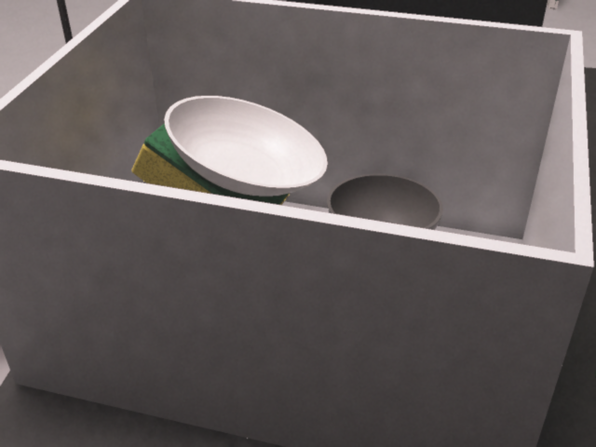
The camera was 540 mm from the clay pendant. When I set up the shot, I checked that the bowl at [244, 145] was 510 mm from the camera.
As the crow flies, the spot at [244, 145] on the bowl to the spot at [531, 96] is 214 mm.
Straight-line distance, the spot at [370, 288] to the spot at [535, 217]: 231 mm.
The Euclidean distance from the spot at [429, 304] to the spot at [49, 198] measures 204 mm.
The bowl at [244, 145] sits 510 mm from the camera.
